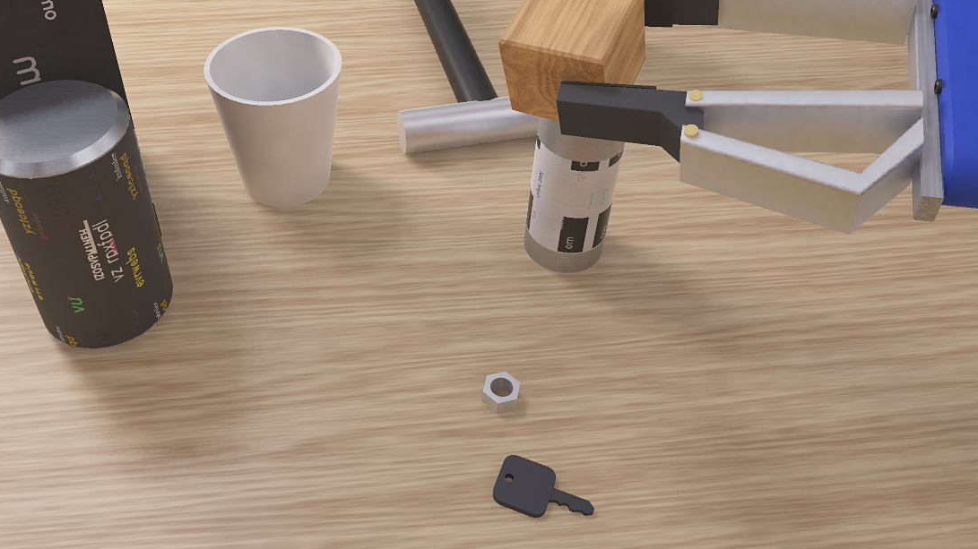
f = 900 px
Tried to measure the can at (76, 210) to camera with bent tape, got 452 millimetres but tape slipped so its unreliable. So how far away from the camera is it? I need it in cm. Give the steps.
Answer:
Real size: about 6.4 cm
Opposite edges: (10, 242), (147, 185)
Size in pixels = sqrt((147 - 10)^2 + (242 - 185)^2) = 148 px
Distance from the camera = focal length * real size / size in pixels = 900 * 6.4 / 148 = 38.9 cm
